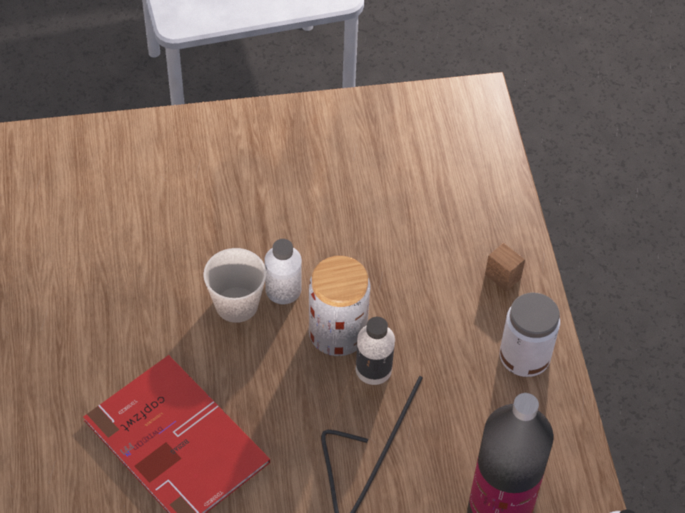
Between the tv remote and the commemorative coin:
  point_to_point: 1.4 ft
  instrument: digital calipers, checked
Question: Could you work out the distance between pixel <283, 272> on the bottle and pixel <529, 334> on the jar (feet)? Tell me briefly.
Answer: It's about 1.2 ft.

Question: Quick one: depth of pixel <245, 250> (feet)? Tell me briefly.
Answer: I'd estimate 7.3 ft.

